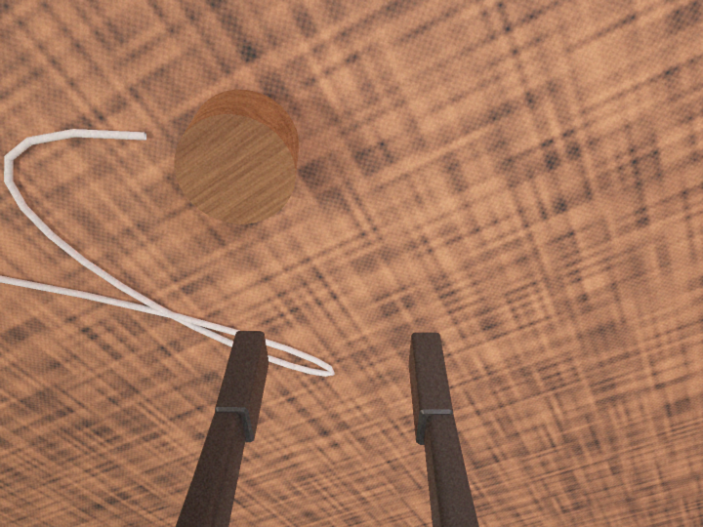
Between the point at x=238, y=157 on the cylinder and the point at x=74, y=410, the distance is 21 centimeters.
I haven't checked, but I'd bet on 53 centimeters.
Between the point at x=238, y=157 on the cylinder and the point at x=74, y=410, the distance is 21 centimeters.
